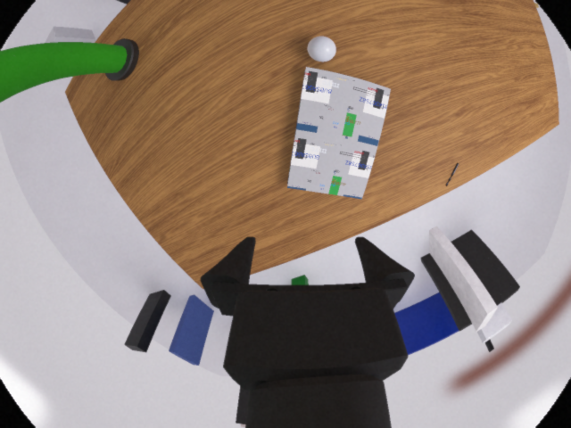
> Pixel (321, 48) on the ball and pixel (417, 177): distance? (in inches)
11.9 in
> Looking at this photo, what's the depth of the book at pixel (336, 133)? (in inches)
11.9 in
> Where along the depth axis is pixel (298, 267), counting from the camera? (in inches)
69 in
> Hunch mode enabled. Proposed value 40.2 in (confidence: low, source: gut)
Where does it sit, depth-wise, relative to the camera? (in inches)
69 in
